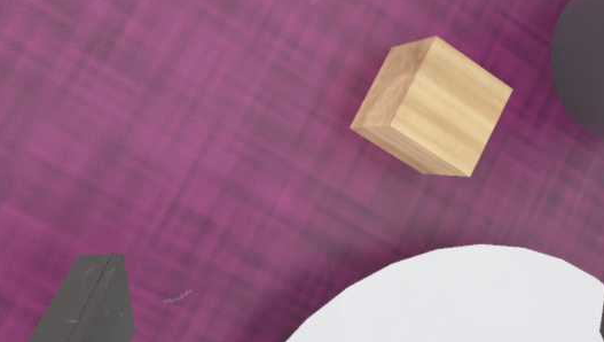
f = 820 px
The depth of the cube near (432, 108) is 22.5cm.
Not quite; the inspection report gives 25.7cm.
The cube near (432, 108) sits 25.7cm from the camera.
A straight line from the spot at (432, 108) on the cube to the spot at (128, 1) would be 10.1cm long.
